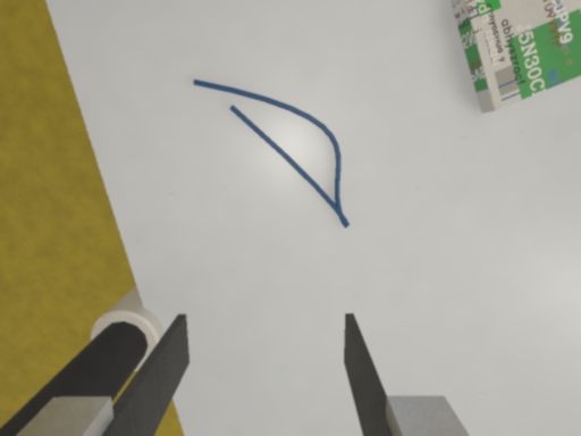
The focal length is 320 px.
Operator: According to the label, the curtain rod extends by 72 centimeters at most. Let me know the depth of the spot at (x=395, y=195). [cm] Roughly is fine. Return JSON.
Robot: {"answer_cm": 39}
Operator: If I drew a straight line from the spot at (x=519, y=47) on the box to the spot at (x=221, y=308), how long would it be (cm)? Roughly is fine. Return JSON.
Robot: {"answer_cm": 45}
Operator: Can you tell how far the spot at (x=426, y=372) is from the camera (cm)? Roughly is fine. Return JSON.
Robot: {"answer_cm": 44}
